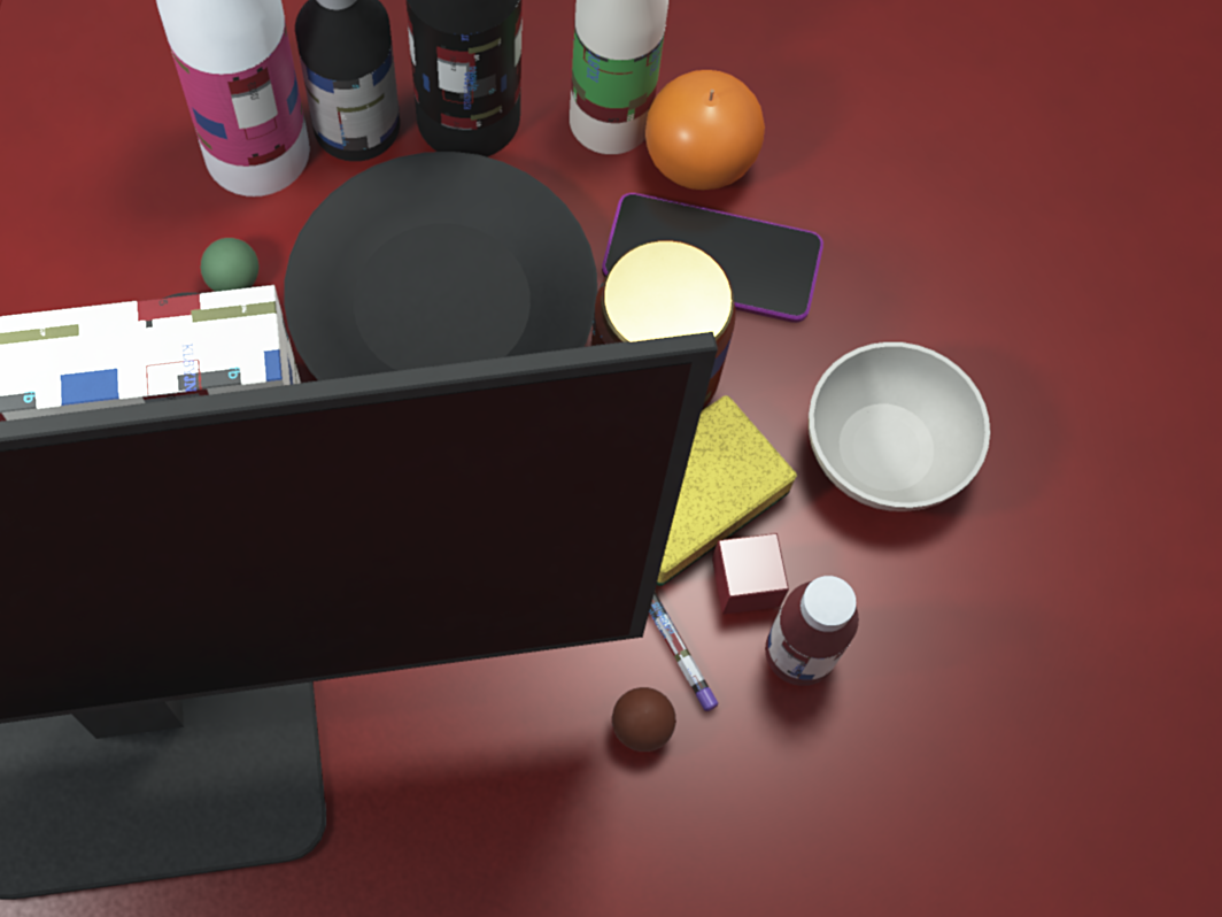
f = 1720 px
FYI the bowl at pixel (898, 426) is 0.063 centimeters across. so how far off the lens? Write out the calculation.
0.063 centimeters can't be right, so I'll go by the picture.
True size: about 11.5 cm
Opposite edges: (809, 426), (989, 426)
Apparent size = 989 - 809 = 180 px
Distance = focal length * true size / apparent size = 1720 * 11.5 / 180 = 109.9 cm
